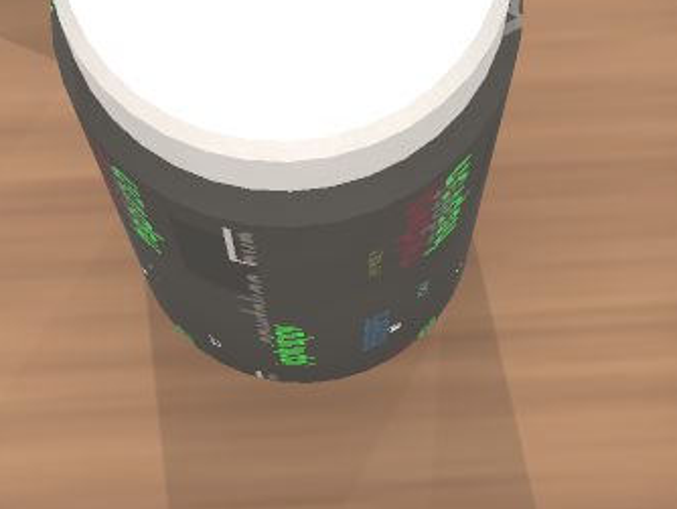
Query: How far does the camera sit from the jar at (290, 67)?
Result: roughly 203 mm
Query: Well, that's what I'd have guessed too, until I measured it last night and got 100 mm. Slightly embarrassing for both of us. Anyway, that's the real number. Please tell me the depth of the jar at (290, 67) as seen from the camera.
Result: 100 mm
